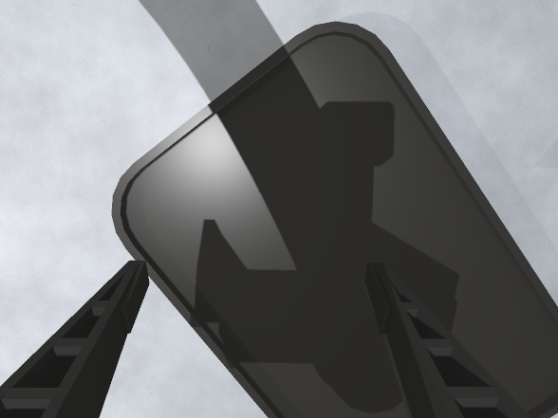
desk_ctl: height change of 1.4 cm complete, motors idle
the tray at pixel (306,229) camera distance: 25.5 cm
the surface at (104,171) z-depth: 24.9 cm
